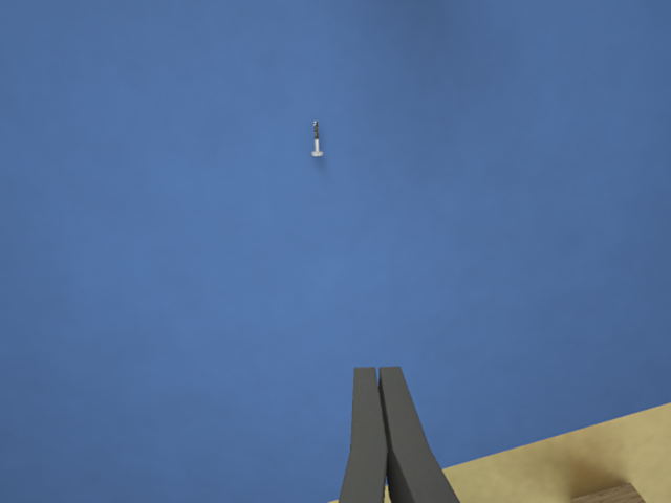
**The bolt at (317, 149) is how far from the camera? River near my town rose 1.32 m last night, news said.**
about 0.337 m

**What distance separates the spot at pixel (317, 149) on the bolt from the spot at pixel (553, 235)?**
about 0.265 m

